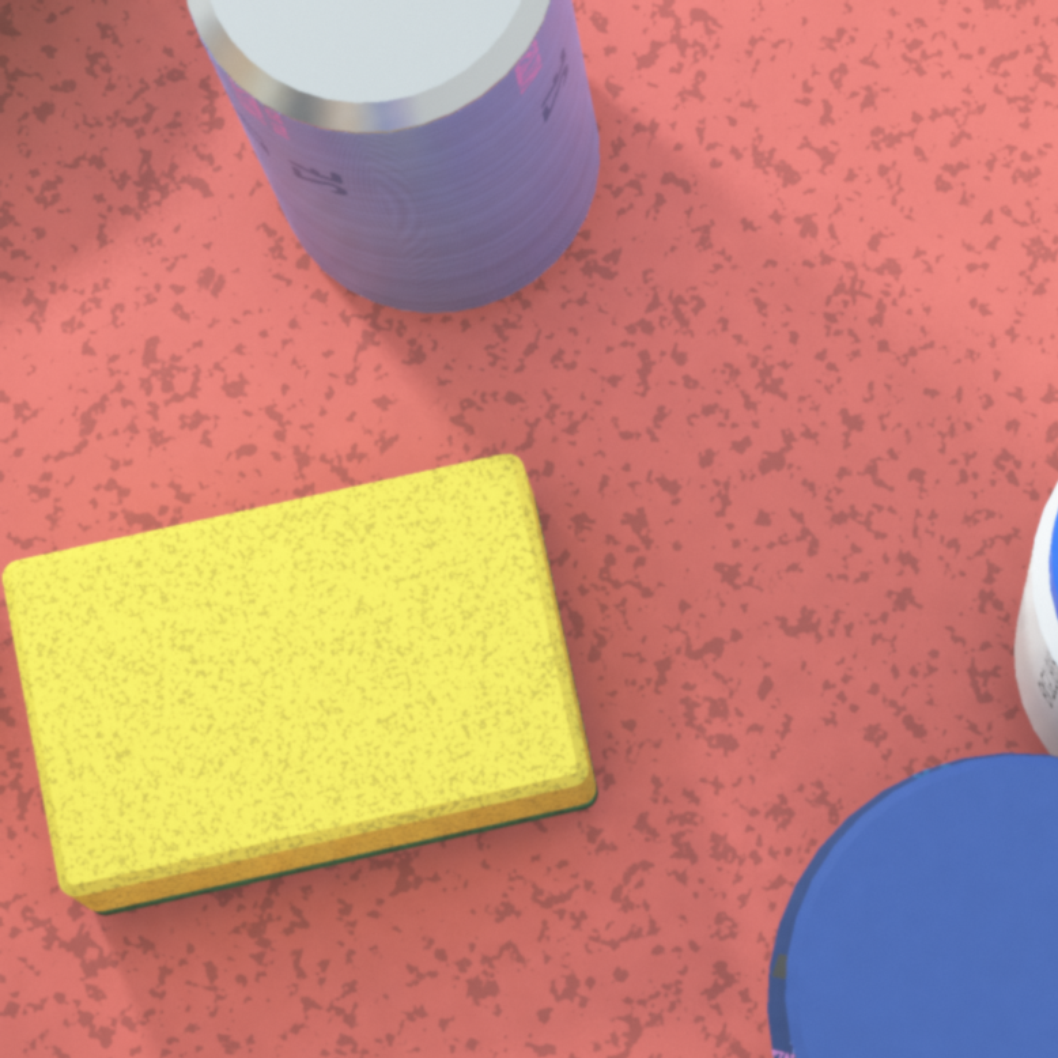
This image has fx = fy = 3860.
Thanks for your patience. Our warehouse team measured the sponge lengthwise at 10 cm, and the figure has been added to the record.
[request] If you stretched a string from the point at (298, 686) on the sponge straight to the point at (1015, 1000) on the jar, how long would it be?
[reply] 16.7 cm
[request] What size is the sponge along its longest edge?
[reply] You said it's 10 cm.
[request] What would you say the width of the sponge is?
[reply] 6.8 cm
